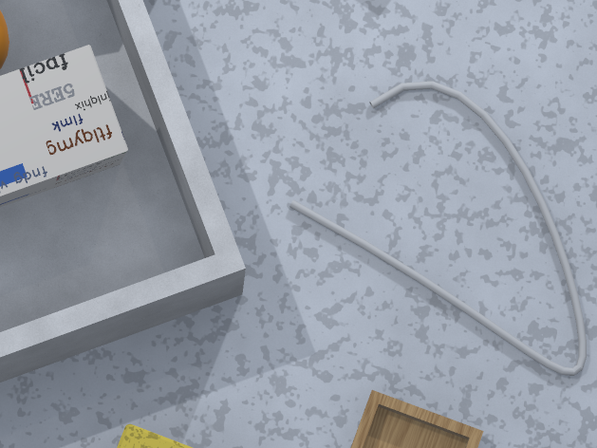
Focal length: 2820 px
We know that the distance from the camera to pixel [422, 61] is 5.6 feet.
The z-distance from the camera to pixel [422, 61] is 5.6 feet.
